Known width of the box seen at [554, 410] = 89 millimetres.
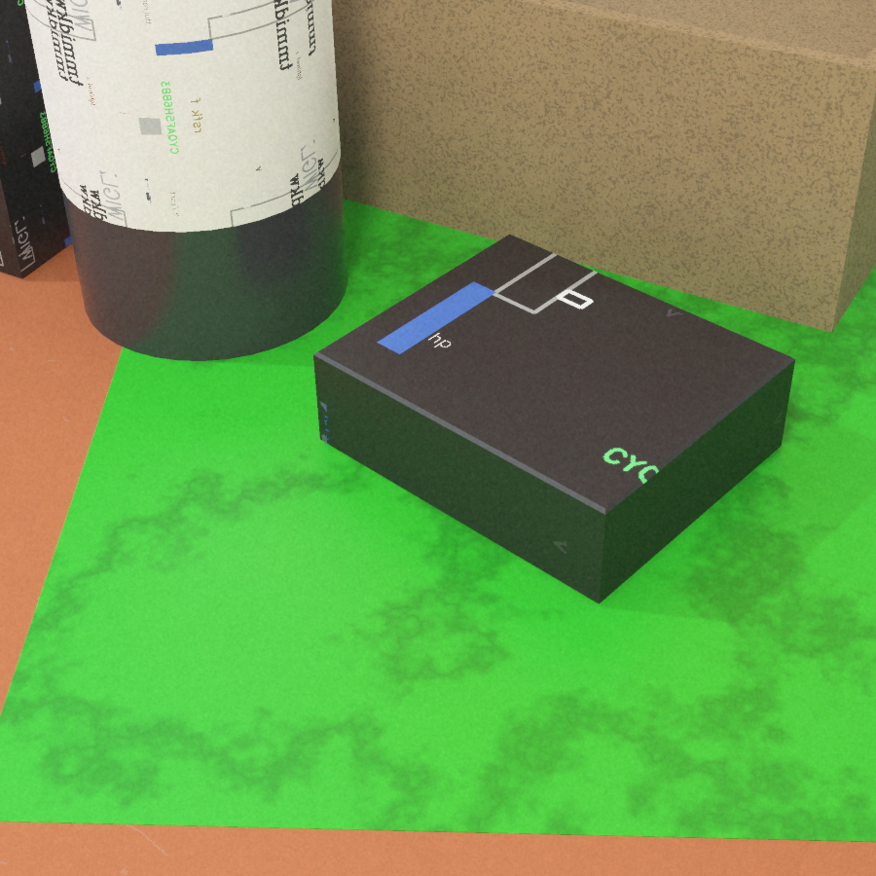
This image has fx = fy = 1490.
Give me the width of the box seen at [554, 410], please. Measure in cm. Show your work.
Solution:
True size ≈ 8.9 cm (from the question)
Answer: 8.9 cm
